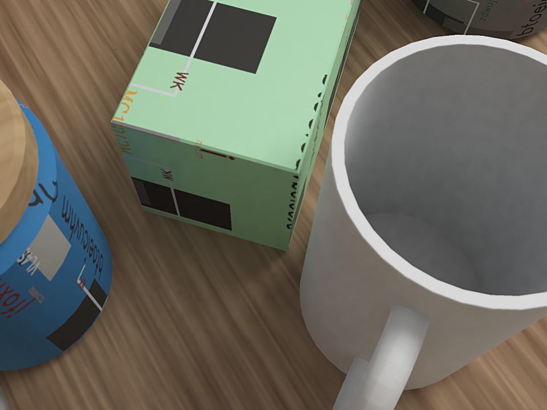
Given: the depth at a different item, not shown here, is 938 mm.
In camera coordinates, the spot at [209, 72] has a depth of 214 mm.
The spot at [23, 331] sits 202 mm from the camera.
